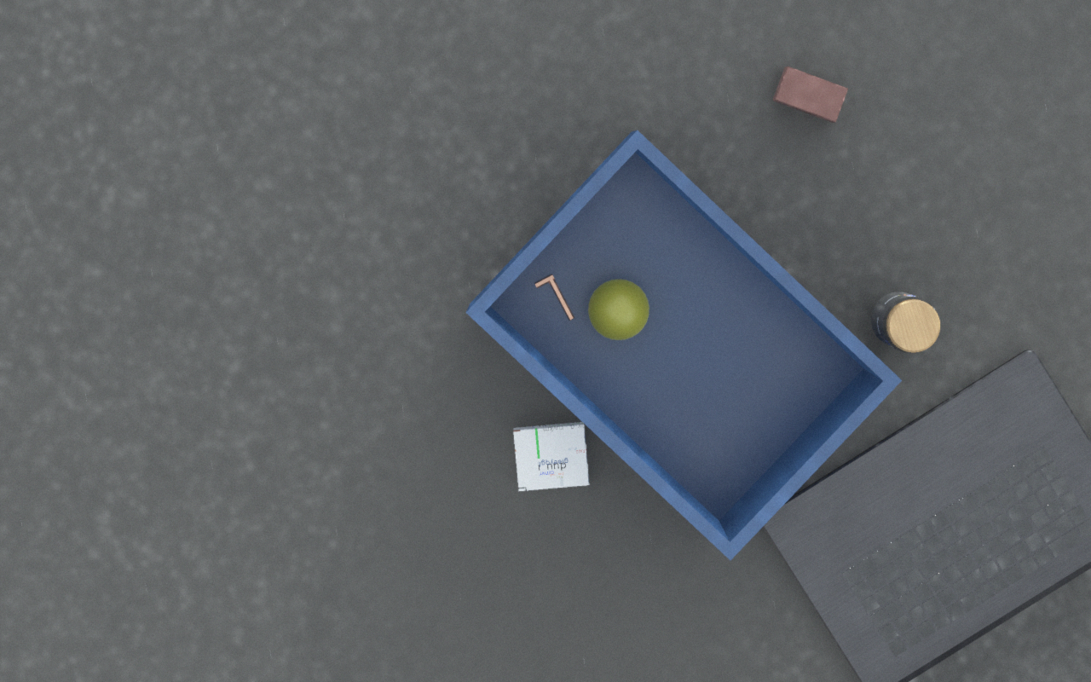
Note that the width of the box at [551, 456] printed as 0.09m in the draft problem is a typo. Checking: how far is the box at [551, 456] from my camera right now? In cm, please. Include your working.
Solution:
Actual span ≈ 7.7 cm
Opposite edges: (515, 459), (585, 453)
Span in the image = √((585 - 515)² + (459 - 453)²) = 70 px
Focal length ≈ 2680 px
Distance = focal length · actual span / span in the image = 2680 · 7.7 / 70 = 294.8 cm
